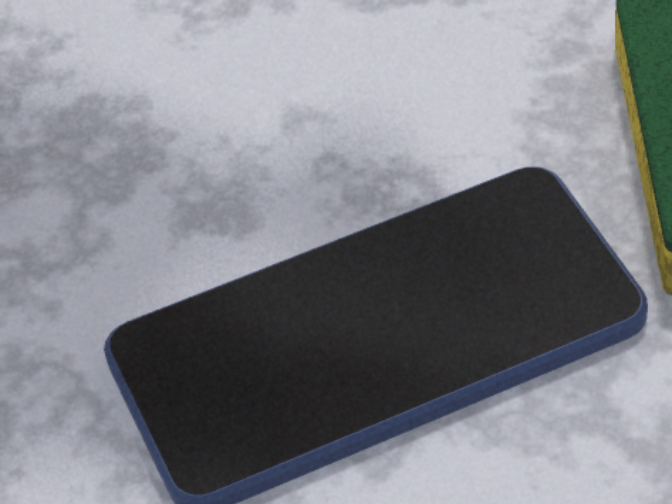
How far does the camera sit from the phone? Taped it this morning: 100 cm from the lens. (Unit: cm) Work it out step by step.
Distance = 100.0 cm (given)
No estimate is needed, so the answer is 100.0 cm.
